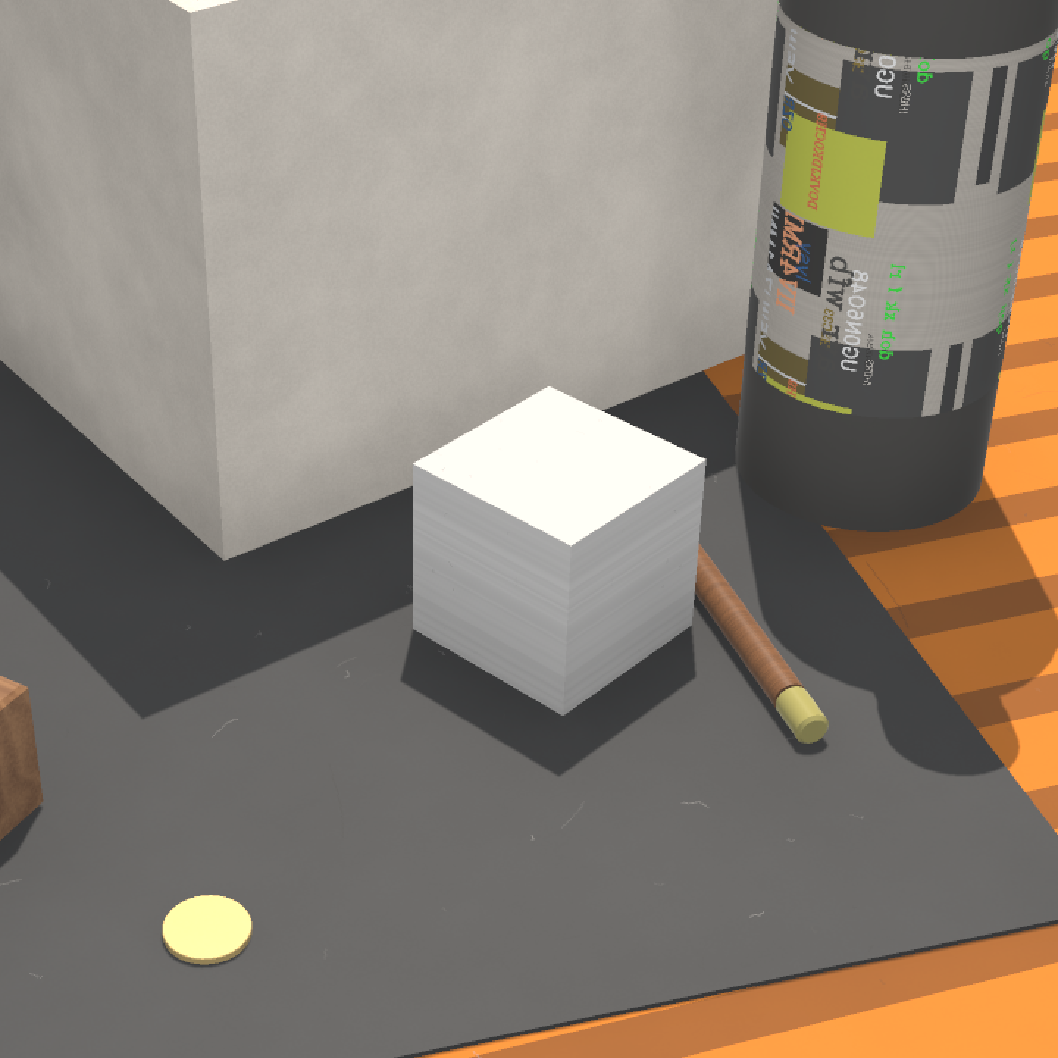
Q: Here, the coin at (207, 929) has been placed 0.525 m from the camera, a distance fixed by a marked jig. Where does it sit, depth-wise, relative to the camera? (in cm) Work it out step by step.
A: Depth ~ 52.5 cm (from the question)
So the depth is 52.5 cm.
